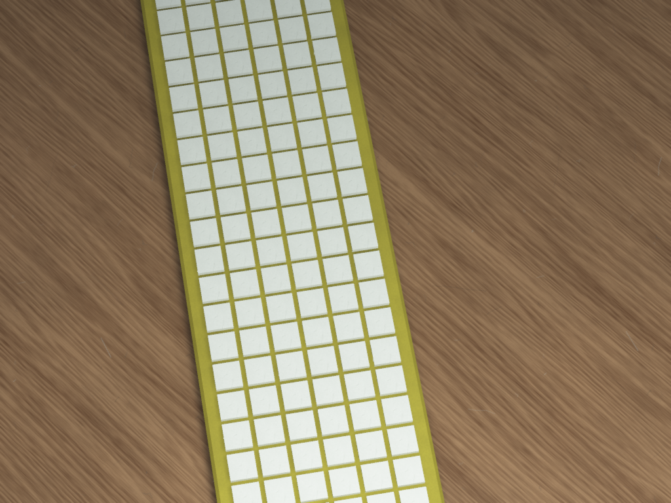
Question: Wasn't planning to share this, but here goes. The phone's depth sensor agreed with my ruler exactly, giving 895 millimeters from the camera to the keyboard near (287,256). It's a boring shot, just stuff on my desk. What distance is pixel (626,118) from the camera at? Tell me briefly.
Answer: The distance between the lens and pixel (626,118) is 938 millimeters.

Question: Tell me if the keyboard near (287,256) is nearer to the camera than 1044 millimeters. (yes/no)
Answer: yes

